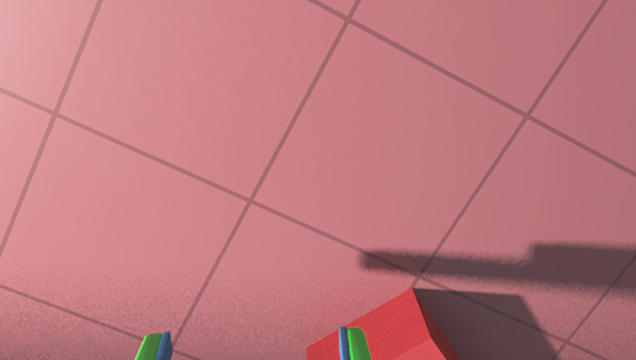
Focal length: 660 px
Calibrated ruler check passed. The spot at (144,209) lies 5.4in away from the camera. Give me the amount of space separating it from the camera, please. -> Based on your figure, 5.4in.
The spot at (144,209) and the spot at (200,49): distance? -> I get 1.4in.
